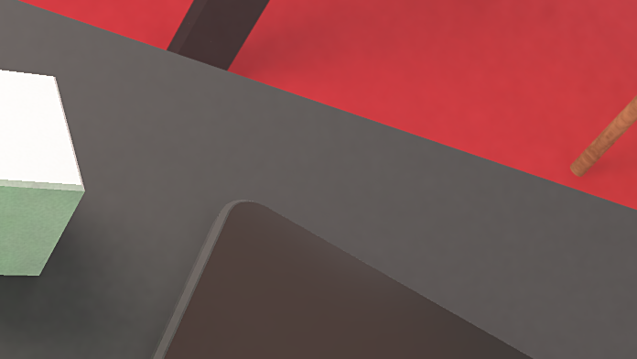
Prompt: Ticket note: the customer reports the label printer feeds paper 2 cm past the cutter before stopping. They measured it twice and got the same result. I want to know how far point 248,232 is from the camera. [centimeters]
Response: 29.6

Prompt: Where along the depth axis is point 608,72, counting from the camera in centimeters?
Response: 229.7

